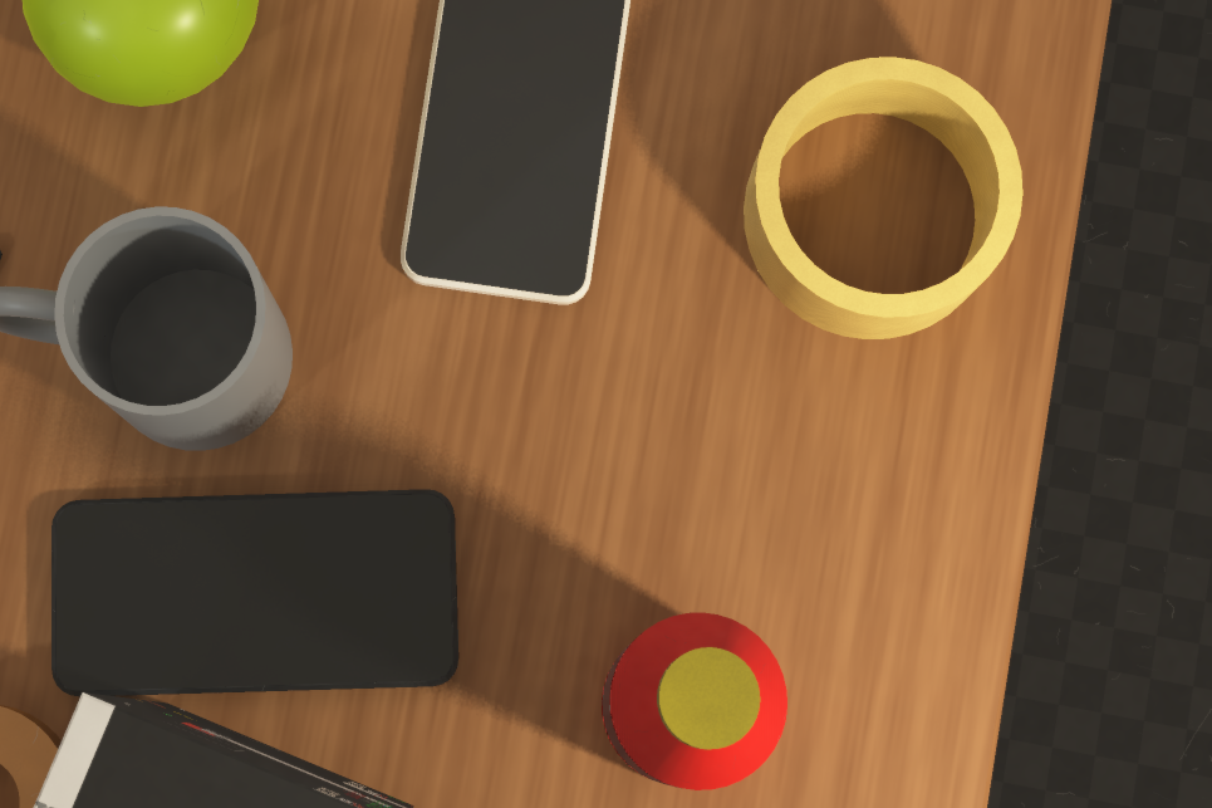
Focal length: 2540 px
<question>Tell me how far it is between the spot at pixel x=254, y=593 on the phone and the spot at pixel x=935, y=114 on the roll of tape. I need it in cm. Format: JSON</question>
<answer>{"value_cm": 29.6}</answer>
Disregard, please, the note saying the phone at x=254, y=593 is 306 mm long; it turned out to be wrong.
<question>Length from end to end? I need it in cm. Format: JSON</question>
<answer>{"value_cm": 14.3}</answer>
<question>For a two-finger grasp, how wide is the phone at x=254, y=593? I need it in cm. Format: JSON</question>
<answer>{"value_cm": 6.9}</answer>
